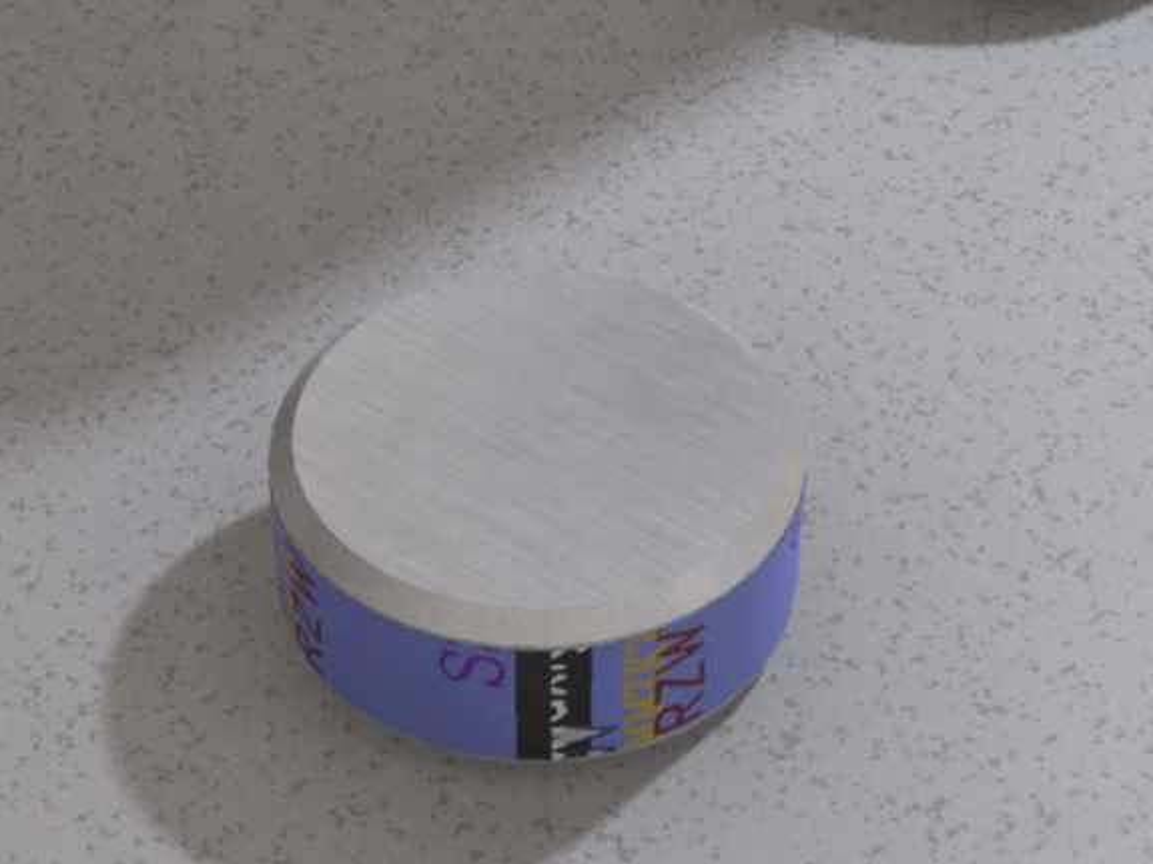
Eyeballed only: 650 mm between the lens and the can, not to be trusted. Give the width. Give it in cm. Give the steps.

Distance ≈ 51.1 cm
Edge pixels: (273, 517), (801, 517)
Size in the image = 801 - 273 = 528 px
Focal length ≈ 3290 px
True size = distance · size in the image / focal length = 51.1 · 528 / 3290 = 8.2 cm
